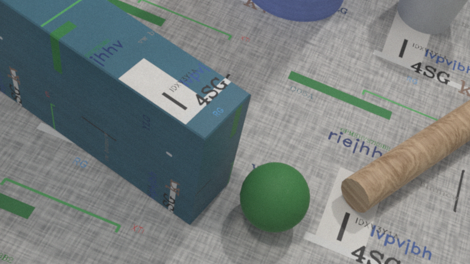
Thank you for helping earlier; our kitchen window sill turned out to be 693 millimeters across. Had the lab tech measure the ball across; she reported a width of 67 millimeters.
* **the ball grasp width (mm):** 67
